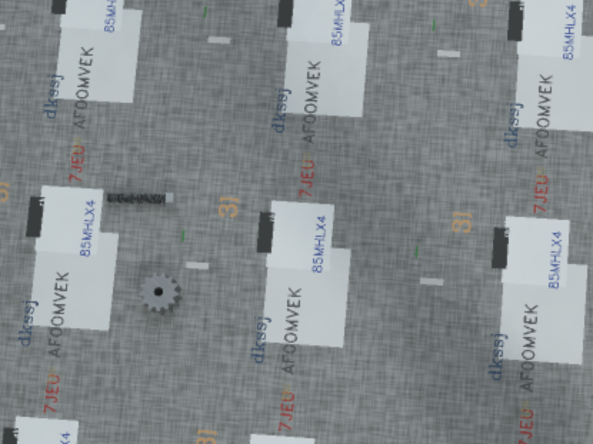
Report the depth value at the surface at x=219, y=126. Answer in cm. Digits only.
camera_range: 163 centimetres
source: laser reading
163
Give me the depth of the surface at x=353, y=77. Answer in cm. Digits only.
162.7
